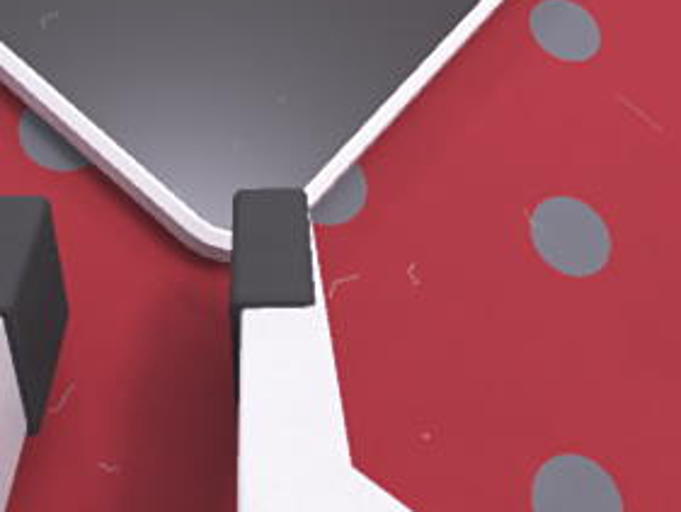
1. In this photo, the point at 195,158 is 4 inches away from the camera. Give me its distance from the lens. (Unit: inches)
4 inches
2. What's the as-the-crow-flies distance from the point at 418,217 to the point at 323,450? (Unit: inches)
2.1 inches
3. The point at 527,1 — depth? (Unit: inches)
5.1 inches
